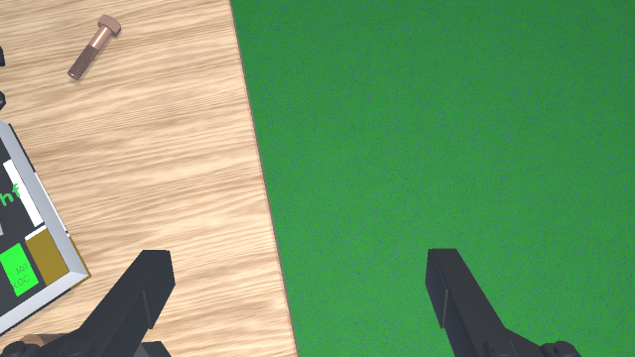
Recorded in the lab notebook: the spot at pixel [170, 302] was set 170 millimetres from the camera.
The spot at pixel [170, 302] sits 170 millimetres from the camera.
